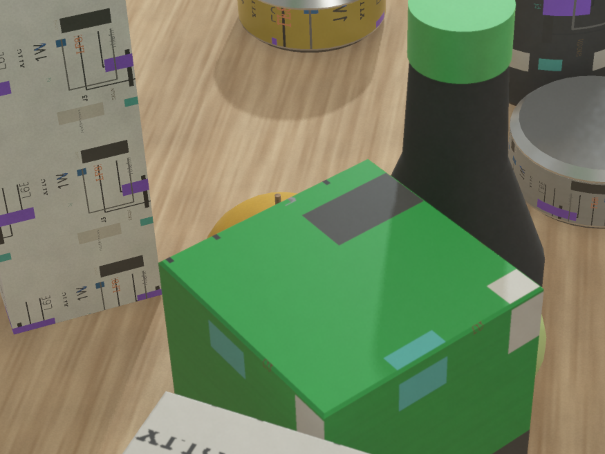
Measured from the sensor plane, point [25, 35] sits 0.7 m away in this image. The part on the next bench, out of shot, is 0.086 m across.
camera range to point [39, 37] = 0.703 m
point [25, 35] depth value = 0.7 m
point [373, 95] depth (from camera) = 0.98 m
